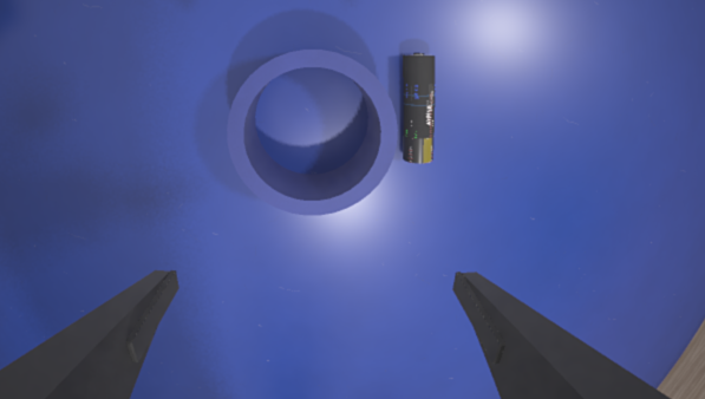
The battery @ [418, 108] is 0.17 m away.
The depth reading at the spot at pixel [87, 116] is 0.17 m.
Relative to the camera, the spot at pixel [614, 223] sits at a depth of 0.23 m.
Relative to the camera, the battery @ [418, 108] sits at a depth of 0.17 m.
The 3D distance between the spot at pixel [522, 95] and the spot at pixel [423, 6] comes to 0.07 m.
